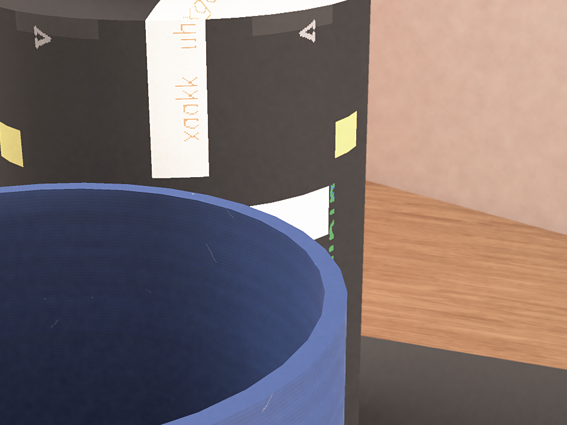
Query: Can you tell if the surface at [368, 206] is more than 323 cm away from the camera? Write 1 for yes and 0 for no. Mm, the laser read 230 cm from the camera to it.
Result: 0
